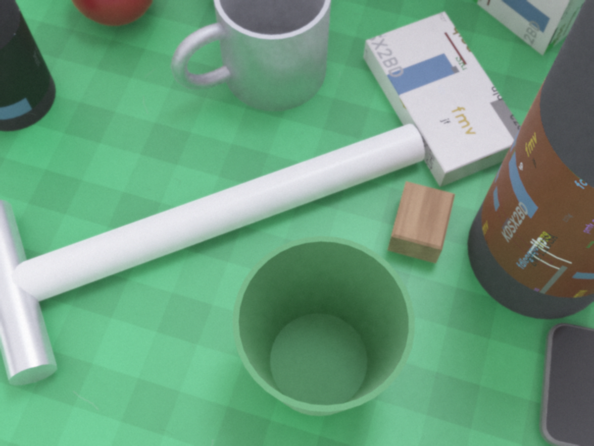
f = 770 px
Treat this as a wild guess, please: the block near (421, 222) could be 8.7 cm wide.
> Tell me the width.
~3.1 cm
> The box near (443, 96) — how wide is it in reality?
~6.4 cm
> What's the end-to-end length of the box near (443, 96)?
~11.4 cm
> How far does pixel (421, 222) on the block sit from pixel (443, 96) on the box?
~9.5 cm
